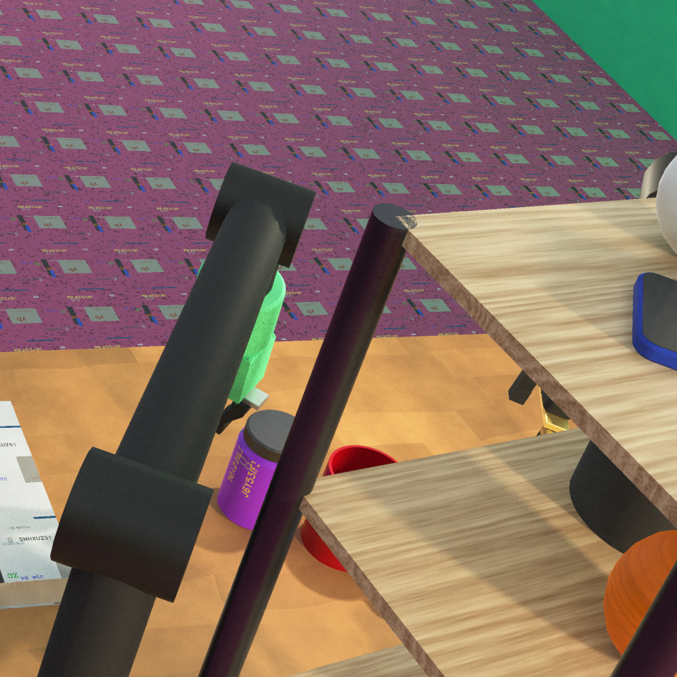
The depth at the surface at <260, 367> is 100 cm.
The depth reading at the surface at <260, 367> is 100 cm.
